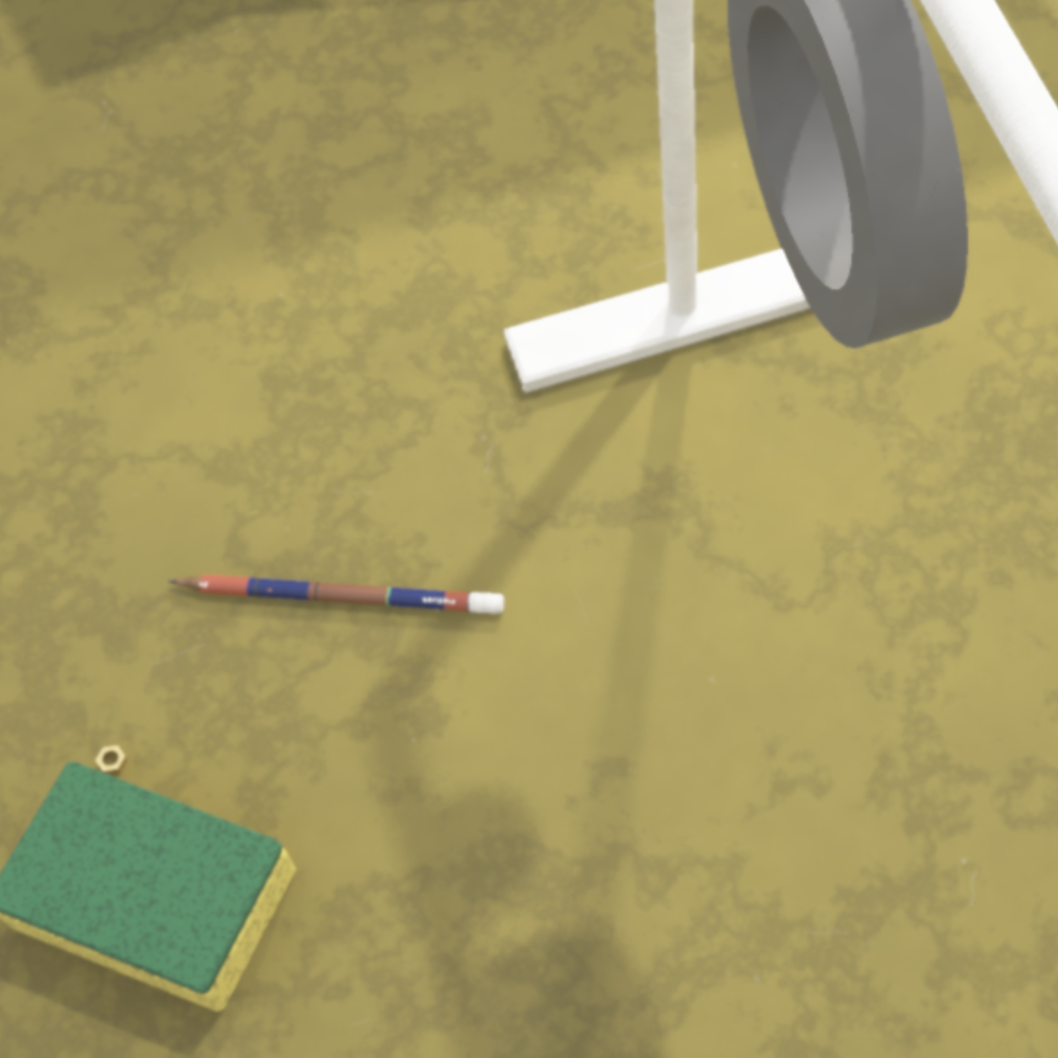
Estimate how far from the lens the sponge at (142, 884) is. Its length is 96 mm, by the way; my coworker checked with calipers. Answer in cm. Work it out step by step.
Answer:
Physical span ≈ 9.6 cm (from the question)
Endpoints: (23, 834), (261, 931)
Span in the image = √((261 - 23)² + (931 - 834)²) = 257 px
Focal length ≈ 1880 px
Depth = focal length · physical span / span in the image = 1880 · 9.6 / 257 = 70.2 cm
